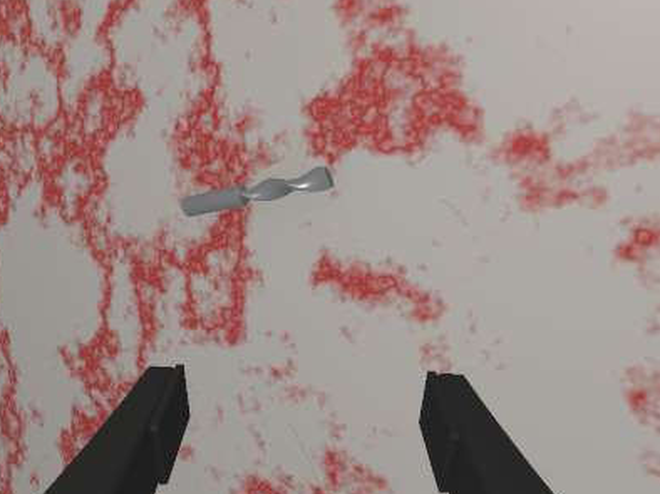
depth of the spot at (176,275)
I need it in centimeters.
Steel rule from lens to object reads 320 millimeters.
32 cm
